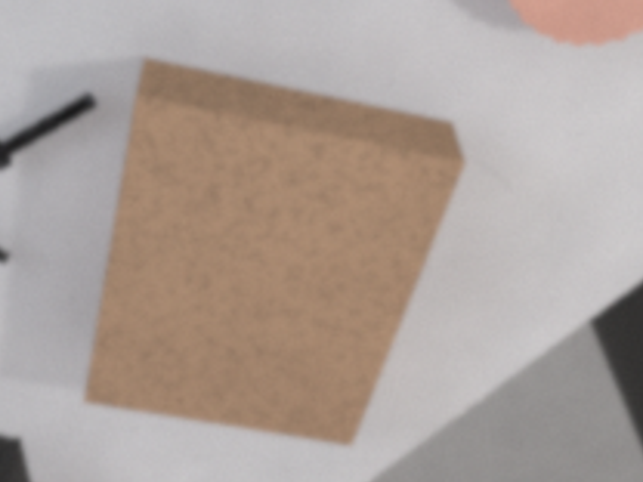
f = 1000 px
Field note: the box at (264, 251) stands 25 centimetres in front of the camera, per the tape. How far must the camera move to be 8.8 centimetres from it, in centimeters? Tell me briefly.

That would be 16.2 centimetres.

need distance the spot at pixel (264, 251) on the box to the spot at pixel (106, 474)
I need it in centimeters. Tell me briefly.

Straight line: 12 centimetres.

